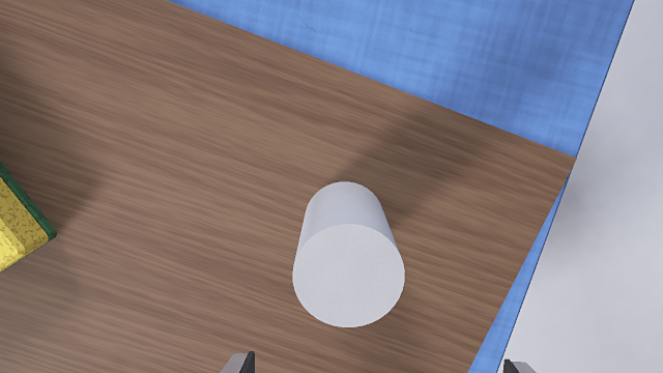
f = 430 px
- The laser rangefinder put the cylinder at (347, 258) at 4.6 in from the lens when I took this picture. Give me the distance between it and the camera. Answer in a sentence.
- It's 4.6 in away.
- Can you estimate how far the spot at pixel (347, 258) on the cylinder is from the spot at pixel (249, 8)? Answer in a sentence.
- I get 3.7 in.
